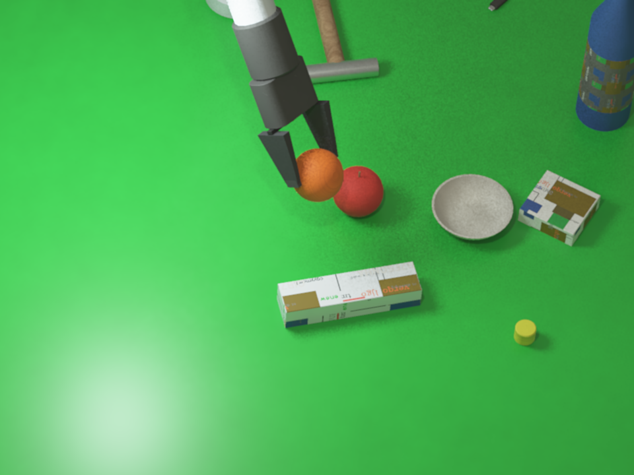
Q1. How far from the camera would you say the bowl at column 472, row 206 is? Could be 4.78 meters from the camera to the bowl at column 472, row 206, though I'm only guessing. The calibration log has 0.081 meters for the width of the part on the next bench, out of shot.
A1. Around 4.22 meters.

